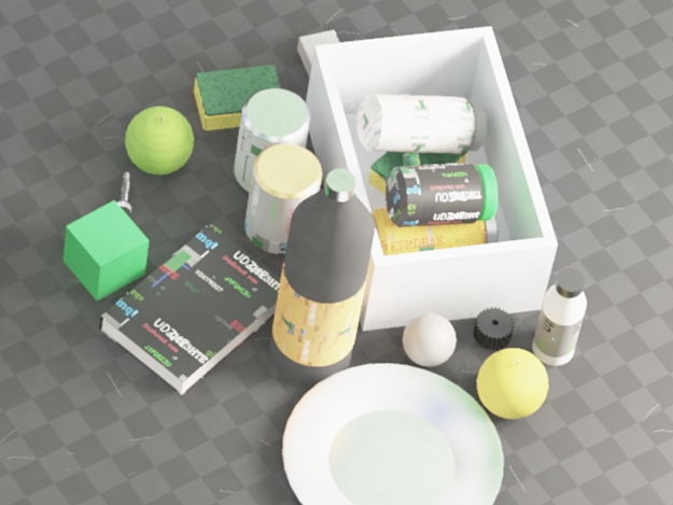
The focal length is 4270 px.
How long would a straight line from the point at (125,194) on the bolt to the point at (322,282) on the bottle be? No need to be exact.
The distance is about 1 foot.
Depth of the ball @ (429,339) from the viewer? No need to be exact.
The ball @ (429,339) sits about 15 feet away.
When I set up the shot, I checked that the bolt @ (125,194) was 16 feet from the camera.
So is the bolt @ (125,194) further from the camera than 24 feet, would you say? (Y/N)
N
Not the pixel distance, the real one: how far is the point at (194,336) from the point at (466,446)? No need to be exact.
It comes to 1 foot.
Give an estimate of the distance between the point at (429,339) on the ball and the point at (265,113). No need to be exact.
Straight line: 1 foot.
